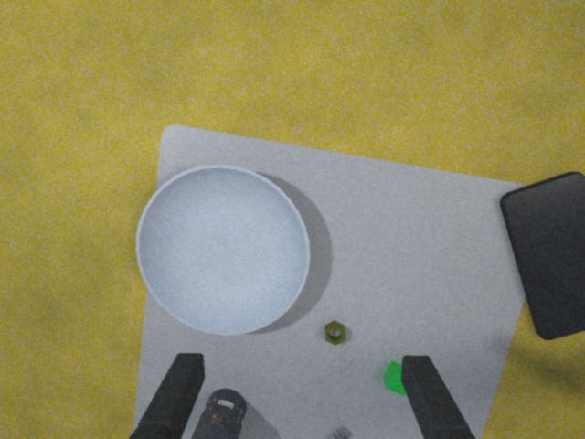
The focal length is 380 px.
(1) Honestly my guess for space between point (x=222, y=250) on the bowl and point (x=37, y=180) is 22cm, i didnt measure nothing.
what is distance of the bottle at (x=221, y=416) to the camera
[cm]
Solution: 36.4cm.
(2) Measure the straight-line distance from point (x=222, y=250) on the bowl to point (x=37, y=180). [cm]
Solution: 19.4cm.
